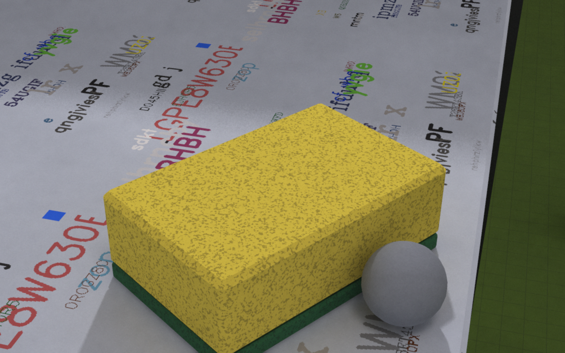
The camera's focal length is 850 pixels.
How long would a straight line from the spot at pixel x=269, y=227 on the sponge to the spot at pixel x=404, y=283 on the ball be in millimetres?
44 mm
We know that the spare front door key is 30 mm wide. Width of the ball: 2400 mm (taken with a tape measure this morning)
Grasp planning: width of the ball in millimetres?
2400 mm can't be right. It looks like about 26 mm.
